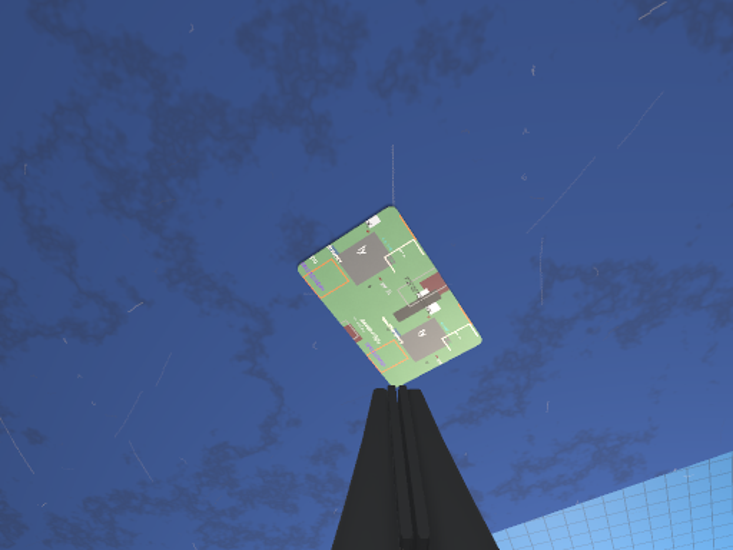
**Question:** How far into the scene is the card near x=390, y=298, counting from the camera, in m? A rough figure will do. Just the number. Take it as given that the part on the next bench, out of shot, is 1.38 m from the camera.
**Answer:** 0.2

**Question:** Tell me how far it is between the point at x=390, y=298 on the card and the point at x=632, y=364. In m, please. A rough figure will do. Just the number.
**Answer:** 0.13

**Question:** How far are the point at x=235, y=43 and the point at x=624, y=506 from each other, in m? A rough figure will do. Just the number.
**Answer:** 0.34

